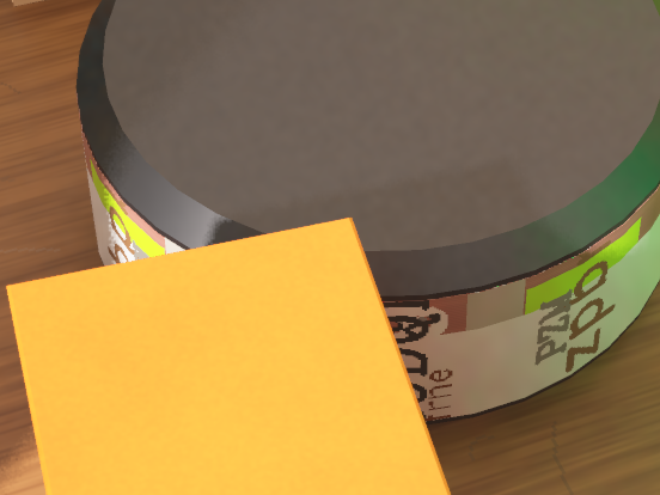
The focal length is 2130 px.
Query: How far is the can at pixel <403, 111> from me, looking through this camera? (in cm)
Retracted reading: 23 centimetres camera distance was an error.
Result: Close to 28.2 centimetres.
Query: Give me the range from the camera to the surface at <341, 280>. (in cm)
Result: Close to 22.9 centimetres.
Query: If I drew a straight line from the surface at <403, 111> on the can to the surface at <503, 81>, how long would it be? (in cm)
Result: It comes to 1.5 centimetres.
